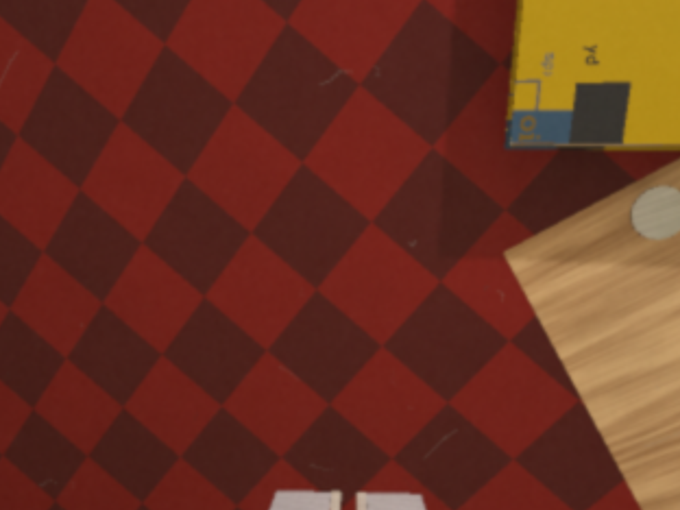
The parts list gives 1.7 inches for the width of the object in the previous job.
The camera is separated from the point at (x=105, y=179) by 10.5 inches.
